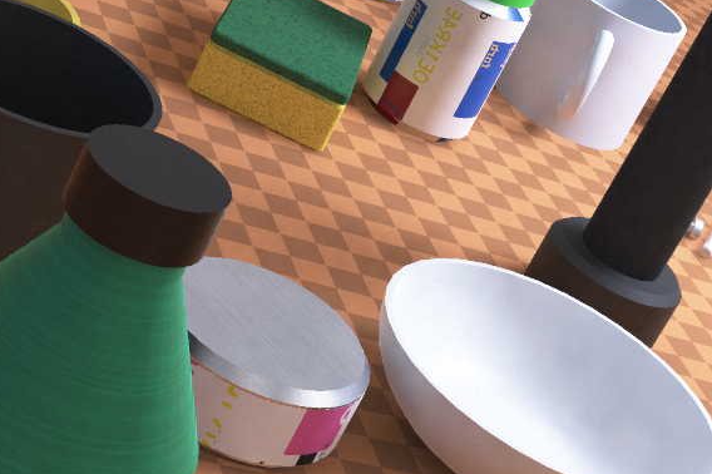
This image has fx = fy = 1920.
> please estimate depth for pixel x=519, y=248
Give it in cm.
93 cm
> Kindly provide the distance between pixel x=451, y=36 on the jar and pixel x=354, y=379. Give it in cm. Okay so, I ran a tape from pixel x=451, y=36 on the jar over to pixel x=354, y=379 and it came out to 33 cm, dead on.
33 cm
